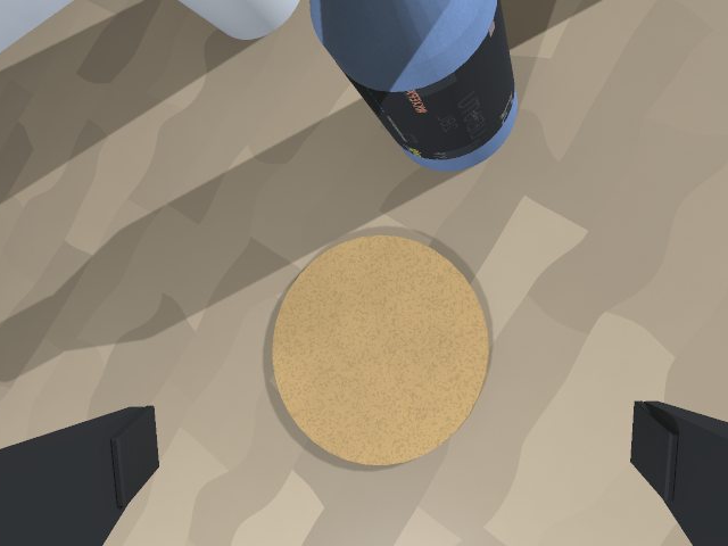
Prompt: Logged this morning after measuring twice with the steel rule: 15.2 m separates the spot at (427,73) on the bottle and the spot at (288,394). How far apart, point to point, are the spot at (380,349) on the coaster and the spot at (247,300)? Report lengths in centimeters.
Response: 7.4 centimetres

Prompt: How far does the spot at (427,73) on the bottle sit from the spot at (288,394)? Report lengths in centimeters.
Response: That 15.2 m doesn't fit this picture. I'd estimate 15.2 centimetres.

